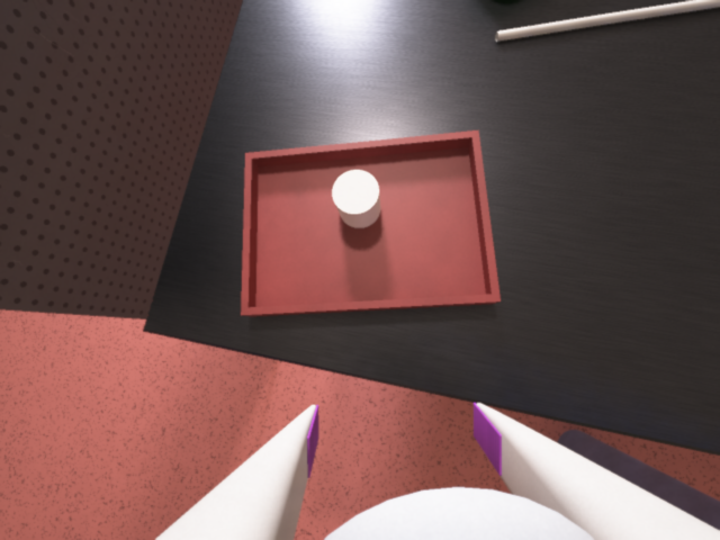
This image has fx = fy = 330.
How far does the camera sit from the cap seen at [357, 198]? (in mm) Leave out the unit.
184

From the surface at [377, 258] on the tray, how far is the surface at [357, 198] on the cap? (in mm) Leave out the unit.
39

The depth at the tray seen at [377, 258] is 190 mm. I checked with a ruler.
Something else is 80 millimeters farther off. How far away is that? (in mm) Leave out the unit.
270

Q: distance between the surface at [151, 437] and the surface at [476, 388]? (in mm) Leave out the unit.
1000

